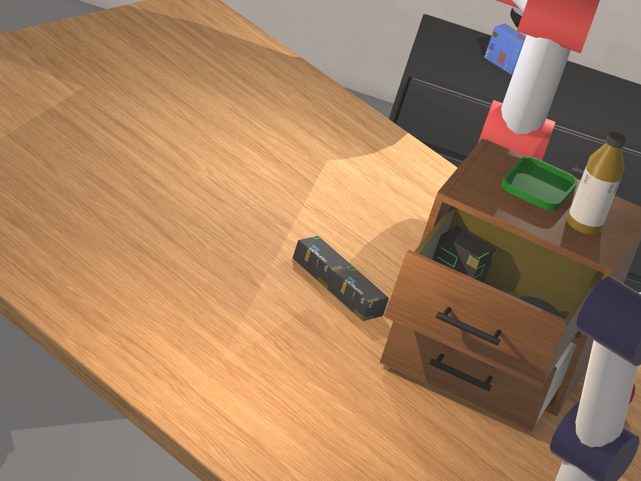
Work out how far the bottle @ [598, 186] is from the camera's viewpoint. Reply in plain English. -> It's about 4.43 metres away.
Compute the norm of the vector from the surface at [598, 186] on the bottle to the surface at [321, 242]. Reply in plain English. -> Just about 0.55 metres.
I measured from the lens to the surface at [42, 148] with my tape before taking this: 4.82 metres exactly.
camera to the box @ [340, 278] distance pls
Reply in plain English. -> The camera is 4.65 metres from the box @ [340, 278].
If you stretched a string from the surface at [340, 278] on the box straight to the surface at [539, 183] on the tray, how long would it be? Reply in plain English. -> I get 0.38 metres.
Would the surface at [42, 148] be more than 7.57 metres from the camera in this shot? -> nope
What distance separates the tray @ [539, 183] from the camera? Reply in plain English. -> 4.56 metres.
